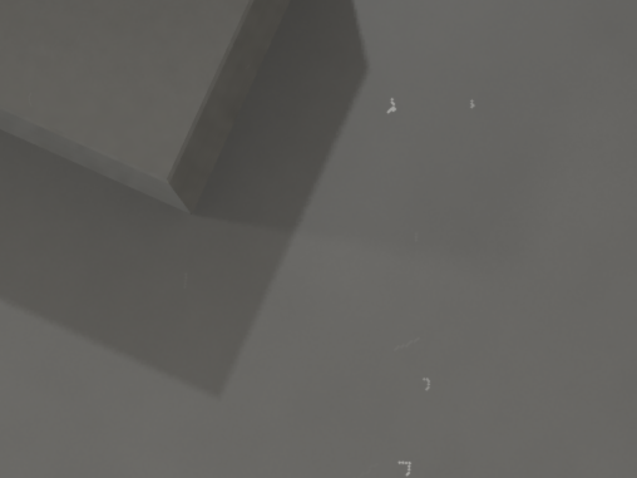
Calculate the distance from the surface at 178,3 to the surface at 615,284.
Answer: 5 inches
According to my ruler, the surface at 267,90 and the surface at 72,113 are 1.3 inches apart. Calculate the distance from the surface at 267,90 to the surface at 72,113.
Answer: 1.3 inches
